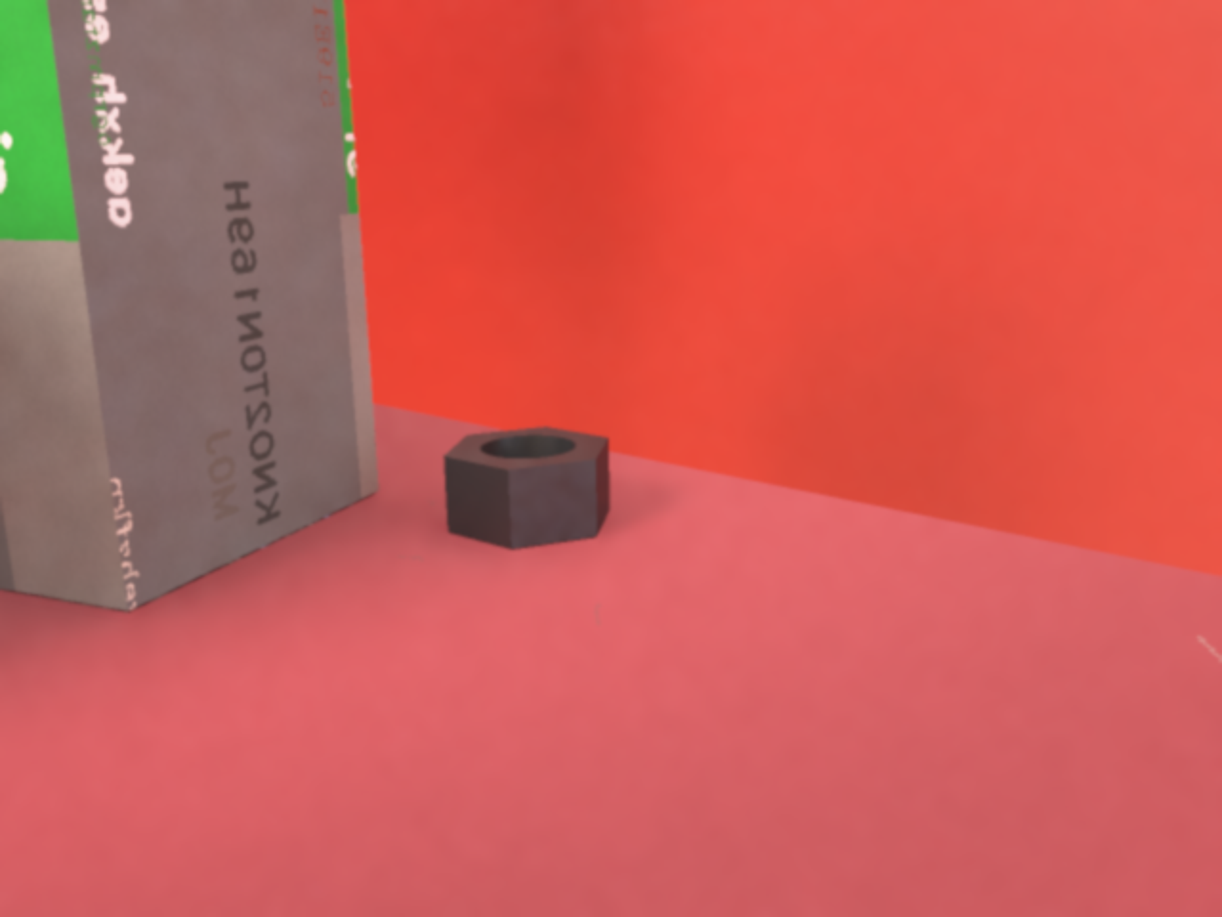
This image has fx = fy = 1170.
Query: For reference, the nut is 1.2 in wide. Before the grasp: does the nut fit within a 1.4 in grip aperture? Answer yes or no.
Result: Yes.
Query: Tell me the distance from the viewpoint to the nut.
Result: 8.3 in from the camera.
